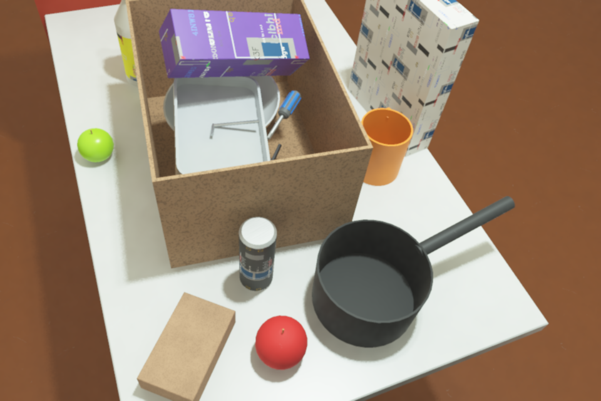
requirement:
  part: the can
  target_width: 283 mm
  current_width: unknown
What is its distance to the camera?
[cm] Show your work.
Real span ≈ 5.0 cm
Endpoints: (239, 254), (274, 254)
Span in pixels = 274 − 239 = 35 px
Focal length ≈ 540 px
Depth = focal length × real span ÷ span in pixels = 540 × 5.0 ÷ 35 = 77.1 cm
